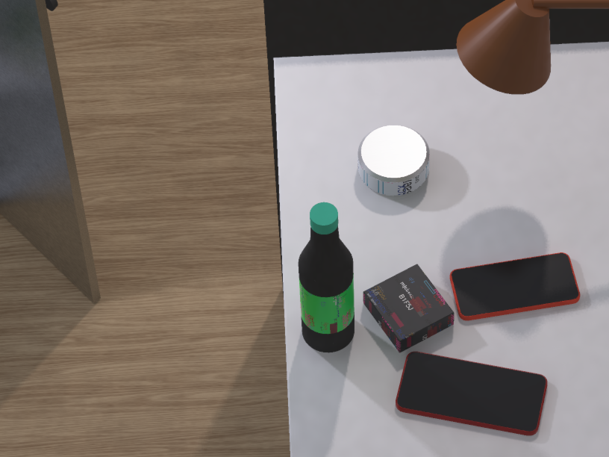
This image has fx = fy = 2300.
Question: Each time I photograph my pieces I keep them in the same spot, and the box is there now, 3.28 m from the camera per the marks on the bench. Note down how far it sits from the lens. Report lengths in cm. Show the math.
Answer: Depth ≈ 328.0 cm (given)
Answer: 328.0 cm
